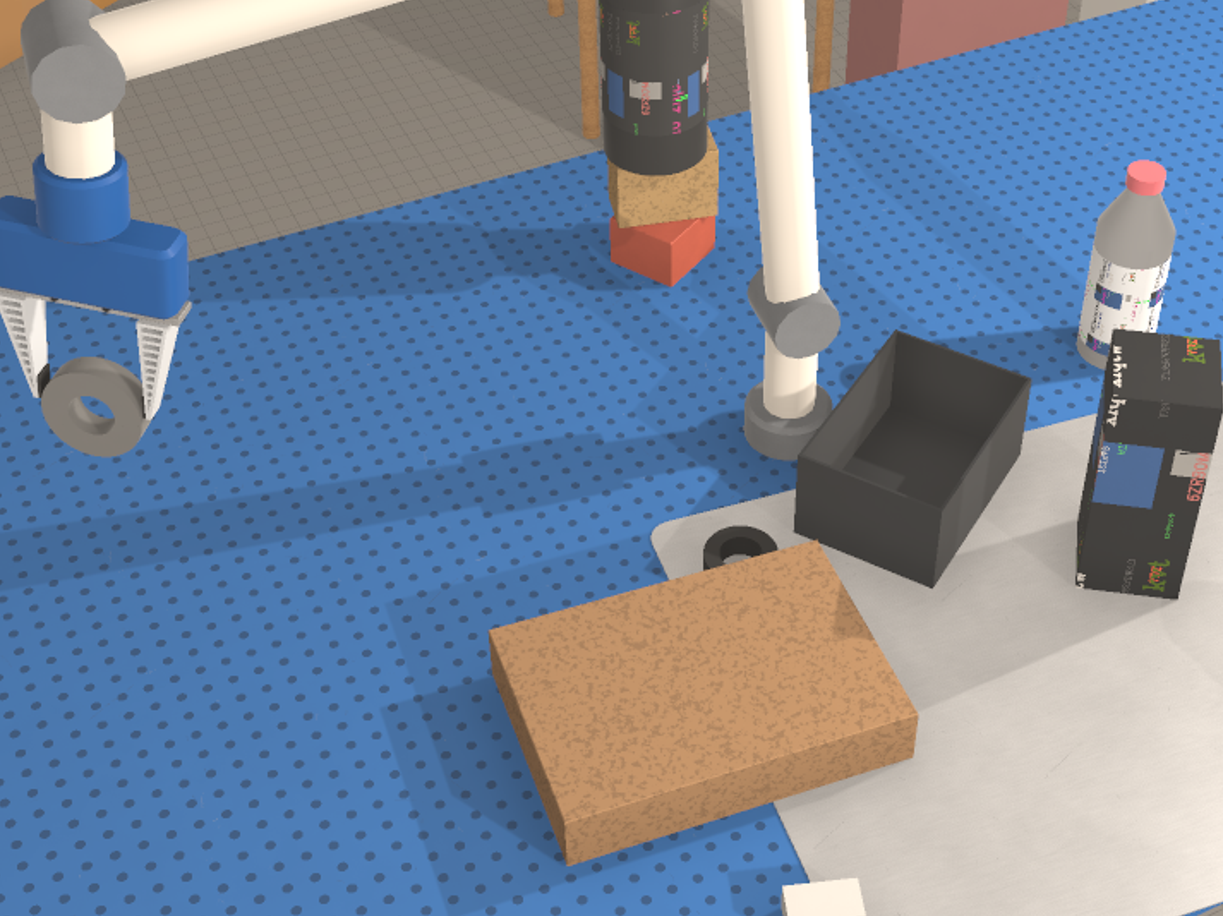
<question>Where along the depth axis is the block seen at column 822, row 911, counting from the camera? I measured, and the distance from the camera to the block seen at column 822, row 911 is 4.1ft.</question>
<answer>4.1ft.</answer>
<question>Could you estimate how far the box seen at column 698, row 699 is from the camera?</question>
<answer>The depth is 4.4ft.</answer>
